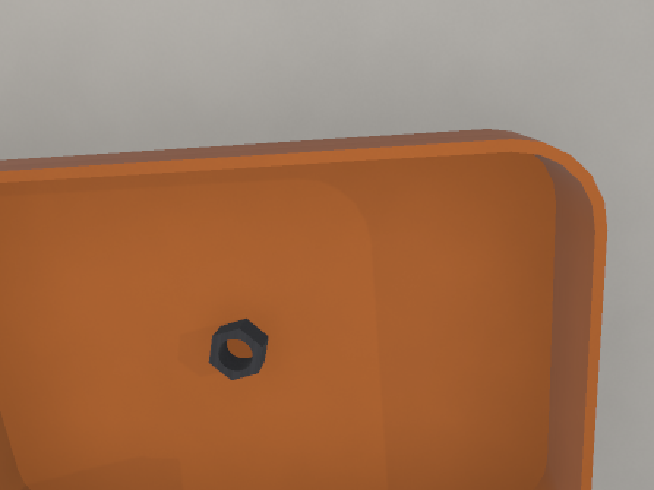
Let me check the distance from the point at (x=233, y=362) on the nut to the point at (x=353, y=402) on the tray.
4.2 centimeters
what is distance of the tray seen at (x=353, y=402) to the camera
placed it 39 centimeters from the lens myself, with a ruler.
39 centimeters
